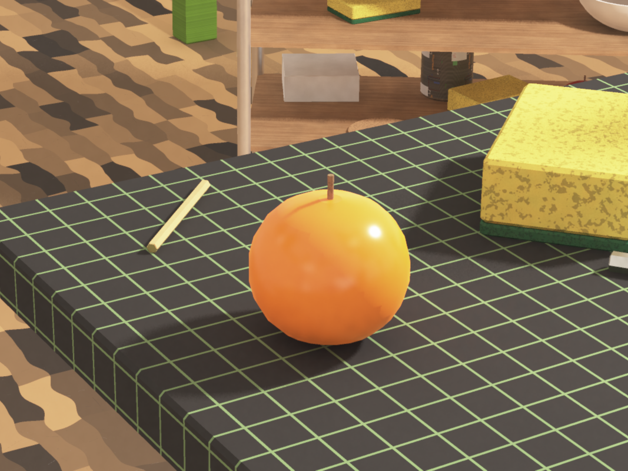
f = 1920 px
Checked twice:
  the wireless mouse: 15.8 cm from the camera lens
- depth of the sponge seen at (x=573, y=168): 84.9 cm
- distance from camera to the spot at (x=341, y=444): 70.3 cm
